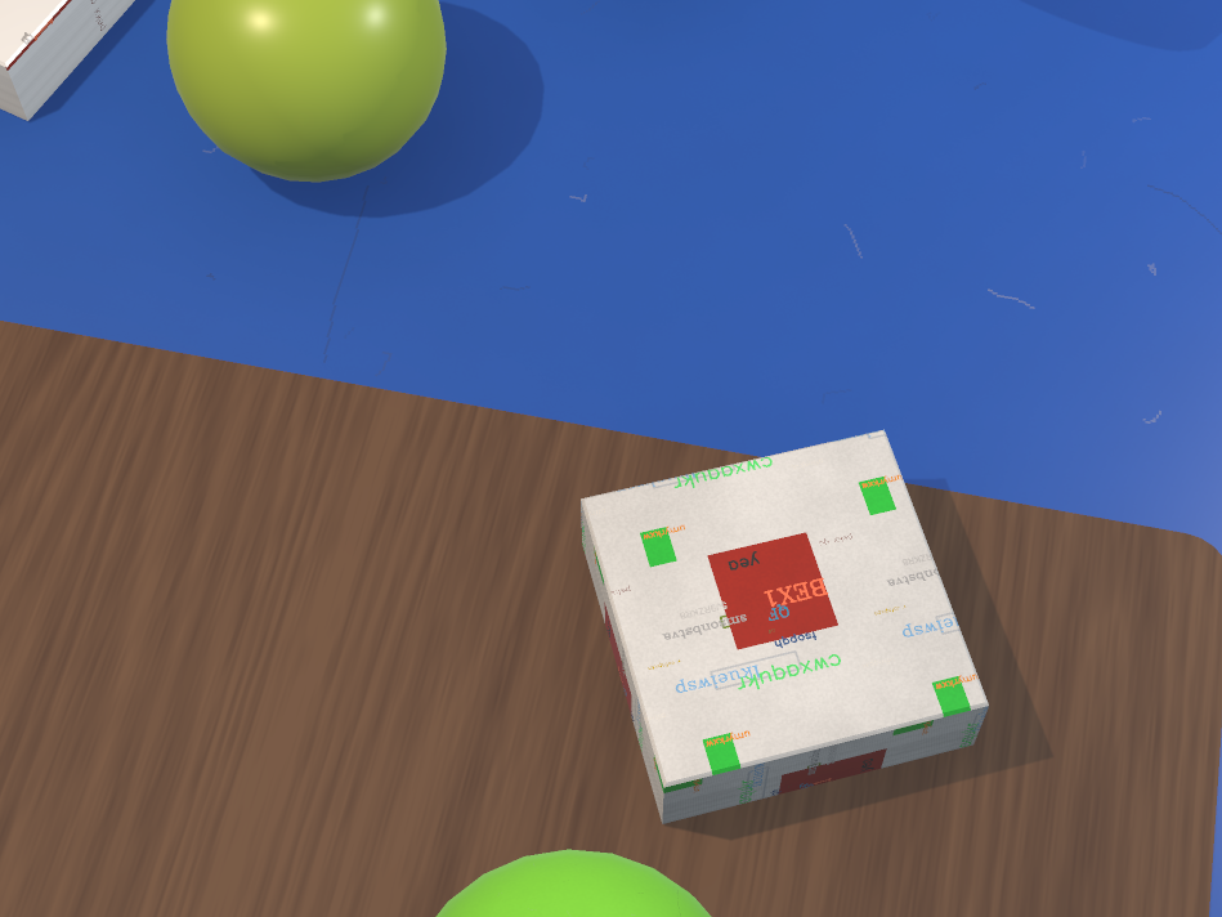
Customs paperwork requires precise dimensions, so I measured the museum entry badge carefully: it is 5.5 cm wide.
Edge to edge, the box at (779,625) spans 8.3 cm.
